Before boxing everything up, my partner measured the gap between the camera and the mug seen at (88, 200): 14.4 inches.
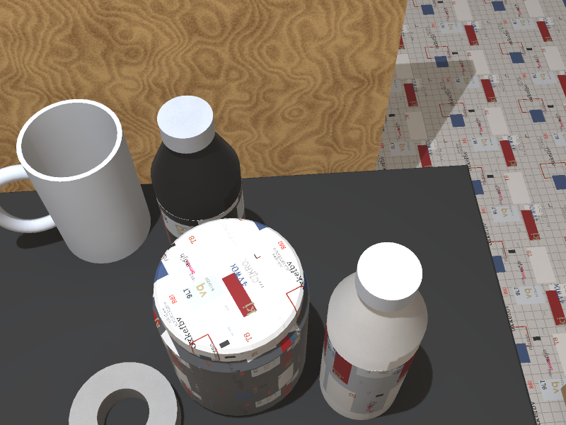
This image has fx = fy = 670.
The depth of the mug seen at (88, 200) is 14.4 inches.
